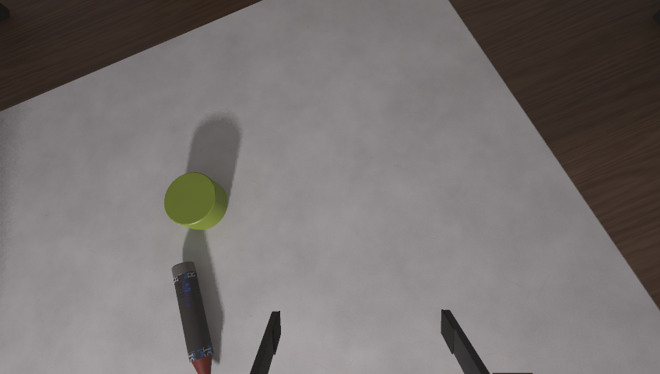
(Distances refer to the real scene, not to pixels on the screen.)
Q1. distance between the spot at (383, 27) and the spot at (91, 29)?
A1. 1.327 metres

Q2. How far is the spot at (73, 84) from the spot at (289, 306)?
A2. 0.346 metres

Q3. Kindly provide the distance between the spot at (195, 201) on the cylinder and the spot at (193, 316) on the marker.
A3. 0.094 metres

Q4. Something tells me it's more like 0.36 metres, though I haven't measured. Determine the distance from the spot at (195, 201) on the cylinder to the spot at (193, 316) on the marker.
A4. 0.094 metres

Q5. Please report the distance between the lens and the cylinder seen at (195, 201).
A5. 0.298 metres

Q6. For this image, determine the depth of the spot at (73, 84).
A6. 0.386 metres

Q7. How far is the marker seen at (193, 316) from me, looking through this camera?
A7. 0.278 metres

